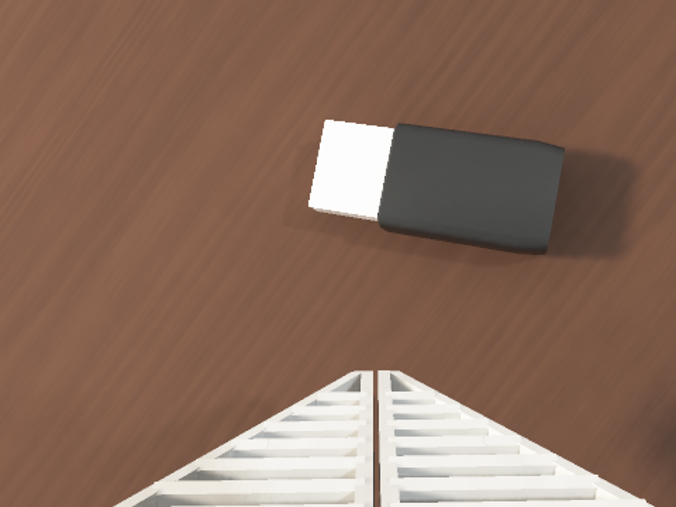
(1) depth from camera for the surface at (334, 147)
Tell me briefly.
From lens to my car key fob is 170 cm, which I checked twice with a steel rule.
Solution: 15.7 cm or so.
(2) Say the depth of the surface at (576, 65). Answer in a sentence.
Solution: I'd say 15.6 cm.
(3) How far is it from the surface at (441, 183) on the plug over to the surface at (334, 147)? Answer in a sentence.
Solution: I'd say 2.8 cm.
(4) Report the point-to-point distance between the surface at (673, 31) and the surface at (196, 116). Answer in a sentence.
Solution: My estimate is 12.6 cm.
